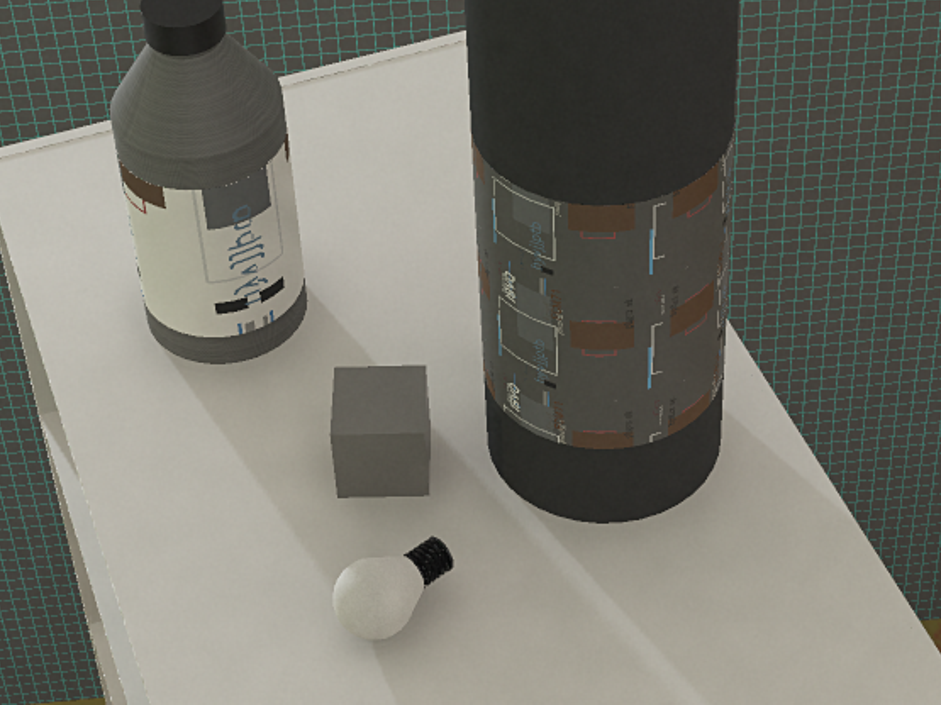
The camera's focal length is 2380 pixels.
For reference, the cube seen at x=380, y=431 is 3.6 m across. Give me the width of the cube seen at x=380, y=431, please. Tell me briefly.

Roughly 3.6 centimeters. The 3.6 m figure must have the wrong number or unit.

